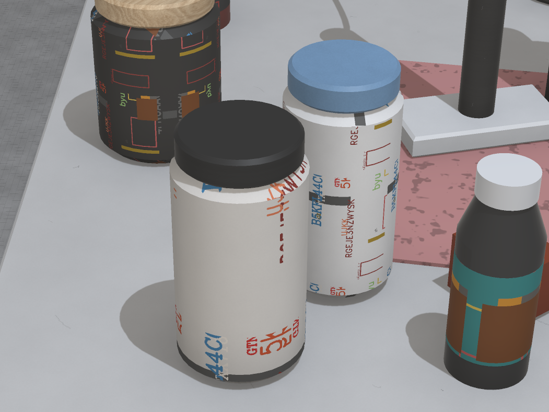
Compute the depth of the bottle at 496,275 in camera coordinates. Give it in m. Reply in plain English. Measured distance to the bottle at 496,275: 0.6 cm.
That 0.6 cm doesn't fit this picture. I'd estimate 0.598 m.
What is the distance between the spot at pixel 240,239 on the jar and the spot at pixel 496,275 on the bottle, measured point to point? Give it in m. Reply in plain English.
Somewhere around 0.121 m.
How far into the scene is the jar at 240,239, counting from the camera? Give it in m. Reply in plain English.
About 0.584 m.
